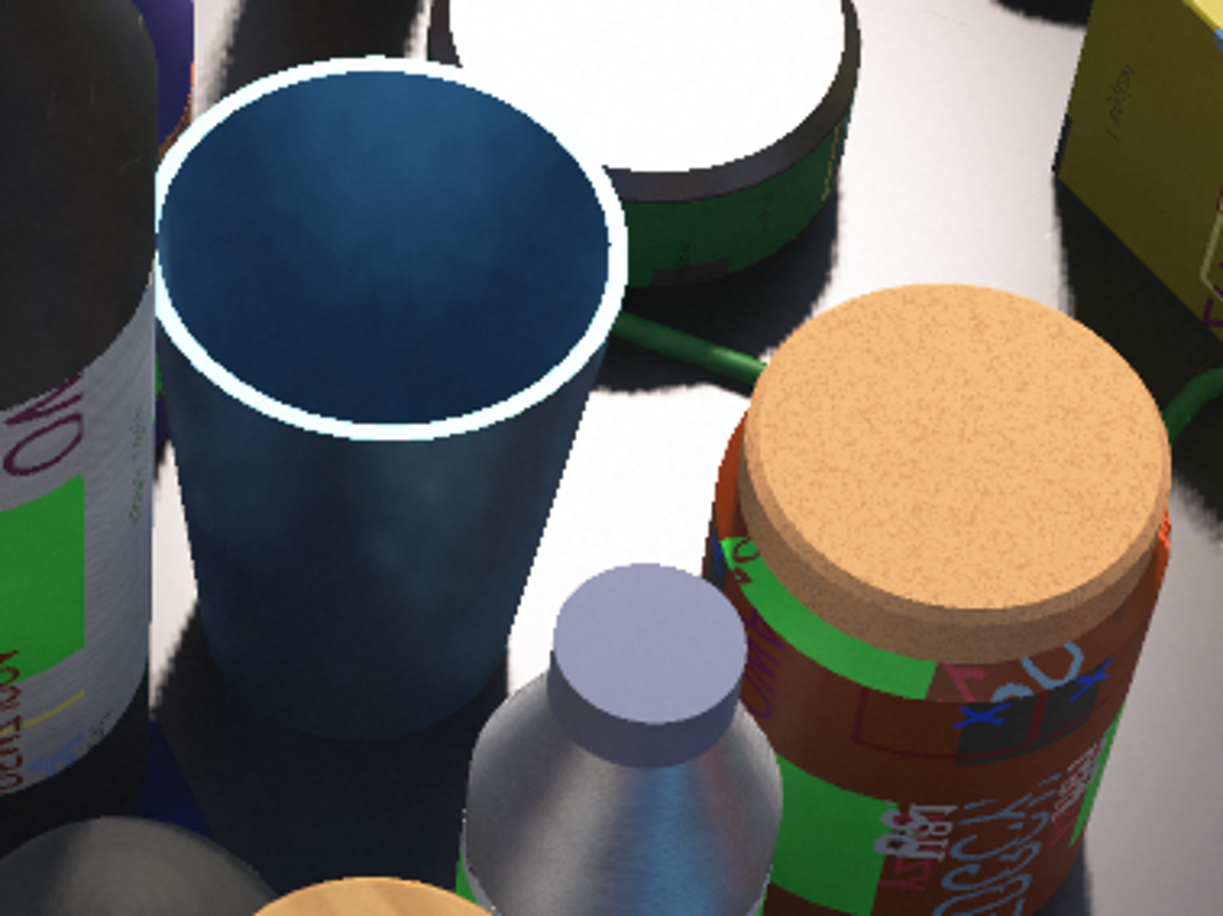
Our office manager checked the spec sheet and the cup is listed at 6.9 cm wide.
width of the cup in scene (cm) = 6.9
